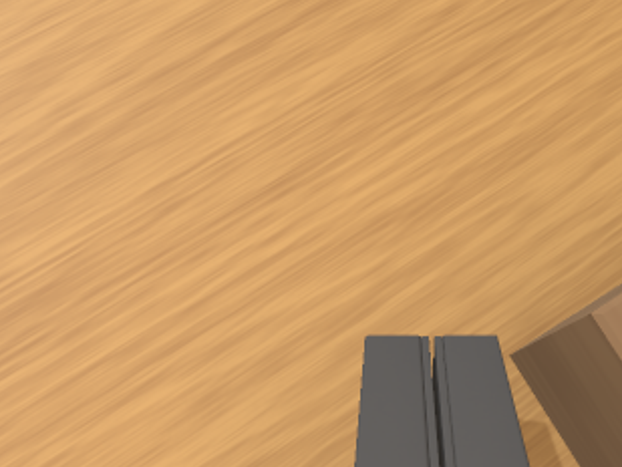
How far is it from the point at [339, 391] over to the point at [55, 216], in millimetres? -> 58mm
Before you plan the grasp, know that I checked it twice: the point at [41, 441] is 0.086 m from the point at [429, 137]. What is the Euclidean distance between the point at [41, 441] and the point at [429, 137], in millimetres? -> Straight line: 86mm.
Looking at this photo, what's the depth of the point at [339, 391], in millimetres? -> The depth is 167mm.
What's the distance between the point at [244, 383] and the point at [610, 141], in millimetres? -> I get 84mm.
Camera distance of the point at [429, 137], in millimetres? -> The camera is 182mm from the point at [429, 137].
